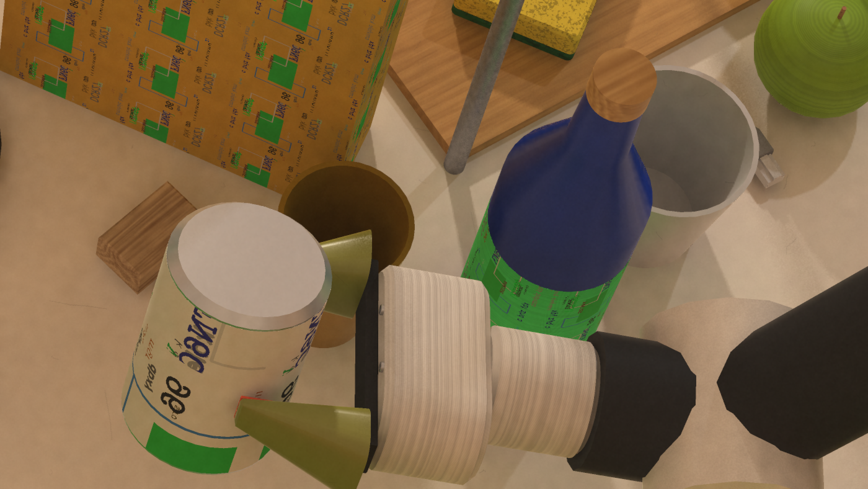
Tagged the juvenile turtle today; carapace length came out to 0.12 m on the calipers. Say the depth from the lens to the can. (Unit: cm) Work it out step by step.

Real span: about 12.6 cm
Edges: (178, 468), (269, 208)
Span in pixels = sqrt((269 - 178)^2 + (468 - 208)^2) = 275 px
Focal length: about 3470 px
Distance from the camera = focal length * real span / span in pixels = 3470 * 12.6 / 275 = 159.0 cm
